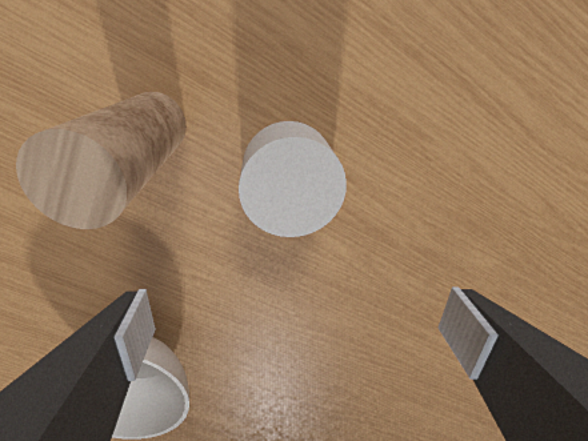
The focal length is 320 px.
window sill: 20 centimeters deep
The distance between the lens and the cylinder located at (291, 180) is 15.2 centimeters.
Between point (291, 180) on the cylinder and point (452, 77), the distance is 9.9 centimeters.
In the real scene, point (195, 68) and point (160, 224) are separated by 9.3 centimeters, point to point.
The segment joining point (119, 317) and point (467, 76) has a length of 18.8 centimeters.
